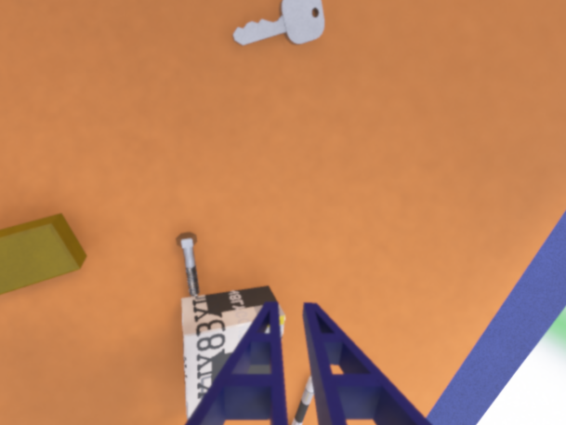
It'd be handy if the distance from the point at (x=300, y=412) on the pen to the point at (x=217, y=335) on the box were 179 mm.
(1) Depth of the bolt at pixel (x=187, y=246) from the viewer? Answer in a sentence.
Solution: That's 138 mm.
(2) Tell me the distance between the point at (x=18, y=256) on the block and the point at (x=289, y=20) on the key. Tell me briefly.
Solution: 157 mm
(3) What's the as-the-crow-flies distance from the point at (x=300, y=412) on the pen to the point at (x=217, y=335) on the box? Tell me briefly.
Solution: Around 160 mm.
